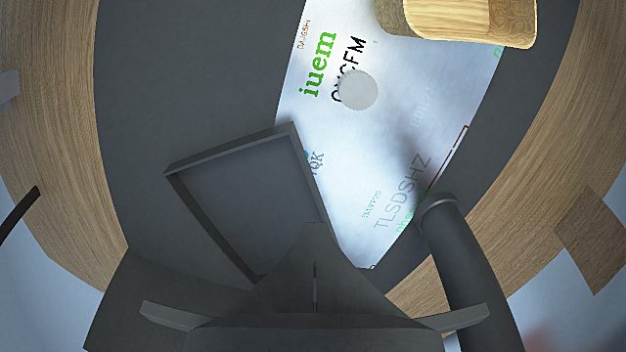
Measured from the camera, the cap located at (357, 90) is 9.2 inches away.
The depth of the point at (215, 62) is 9.1 inches.
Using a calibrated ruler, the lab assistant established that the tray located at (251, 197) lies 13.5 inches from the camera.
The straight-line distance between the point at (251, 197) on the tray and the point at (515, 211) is 83.3 inches.
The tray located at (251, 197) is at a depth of 13.5 inches.
